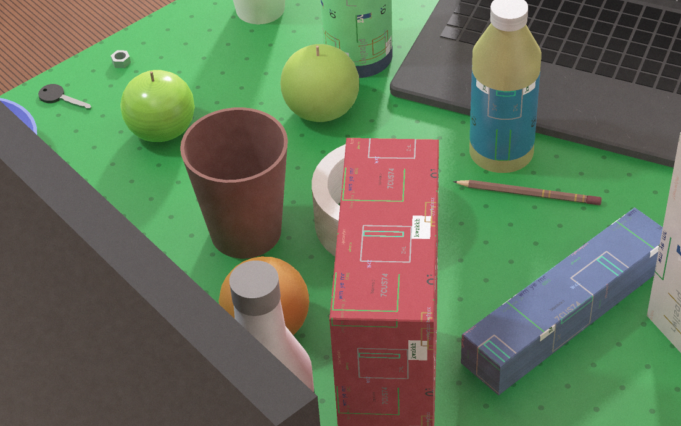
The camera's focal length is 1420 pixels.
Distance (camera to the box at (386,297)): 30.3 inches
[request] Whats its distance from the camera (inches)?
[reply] The scene depth at the box at (386,297) is 30.3 inches.
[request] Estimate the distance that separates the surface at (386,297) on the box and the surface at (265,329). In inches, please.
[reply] The straight-line distance between the surface at (386,297) on the box and the surface at (265,329) is 2.7 inches.
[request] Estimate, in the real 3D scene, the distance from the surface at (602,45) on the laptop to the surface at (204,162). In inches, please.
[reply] The vector from the surface at (602,45) on the laptop to the surface at (204,162) has a length of 14.2 inches.
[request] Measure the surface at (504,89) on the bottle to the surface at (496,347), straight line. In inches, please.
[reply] The Euclidean distance from the surface at (504,89) on the bottle to the surface at (496,347) measures 7.9 inches.
